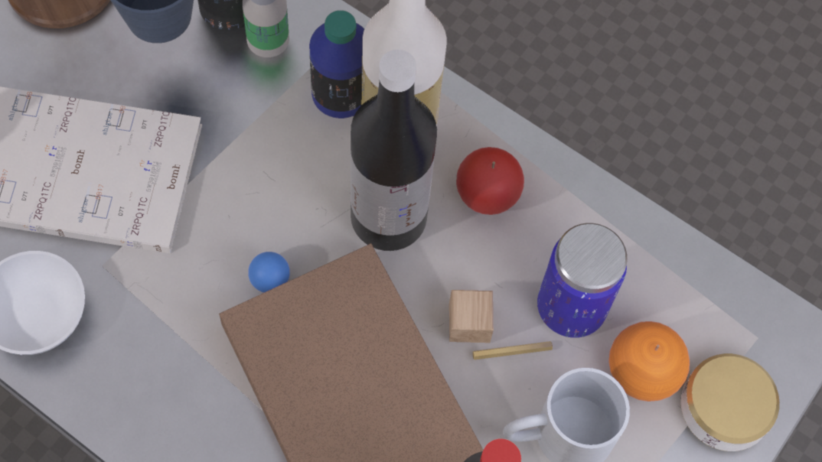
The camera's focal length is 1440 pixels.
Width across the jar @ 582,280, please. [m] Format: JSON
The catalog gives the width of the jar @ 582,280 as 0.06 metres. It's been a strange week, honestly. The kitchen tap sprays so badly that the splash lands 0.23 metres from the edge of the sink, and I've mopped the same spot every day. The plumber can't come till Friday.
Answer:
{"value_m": 0.06}
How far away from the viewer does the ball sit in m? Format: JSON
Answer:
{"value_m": 1.26}
